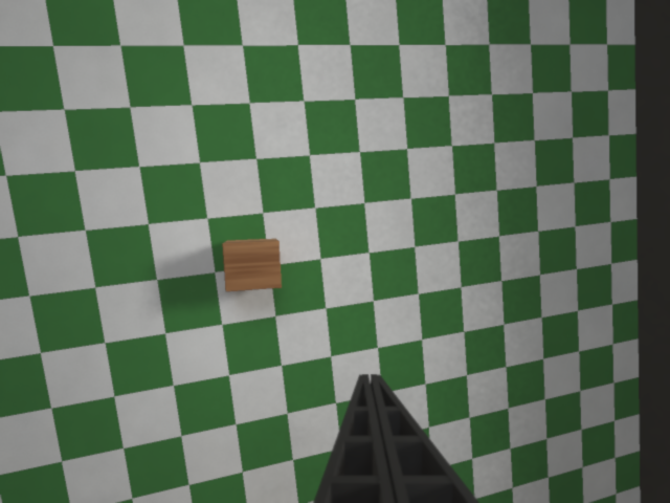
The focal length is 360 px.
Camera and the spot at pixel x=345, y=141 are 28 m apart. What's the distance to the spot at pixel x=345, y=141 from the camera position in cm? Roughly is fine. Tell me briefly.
About 28 centimeters, going by the photo. Is 28 m a typo?
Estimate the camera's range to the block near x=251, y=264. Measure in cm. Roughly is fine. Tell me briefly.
Close to 23 centimeters.
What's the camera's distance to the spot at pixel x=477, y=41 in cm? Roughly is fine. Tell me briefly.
Maybe 30 centimeters.
